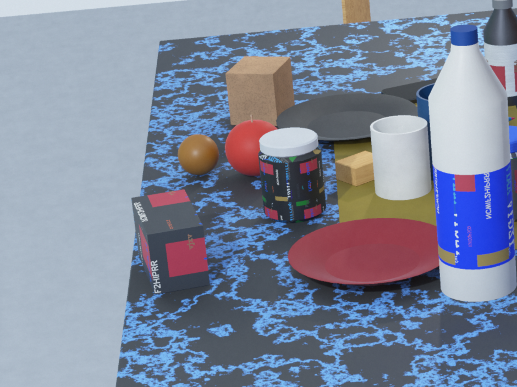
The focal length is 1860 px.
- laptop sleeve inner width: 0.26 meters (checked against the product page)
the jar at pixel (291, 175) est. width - 0.08 meters
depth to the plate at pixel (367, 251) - 2.26 meters
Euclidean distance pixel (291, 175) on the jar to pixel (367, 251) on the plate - 0.16 meters
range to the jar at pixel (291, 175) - 2.35 meters
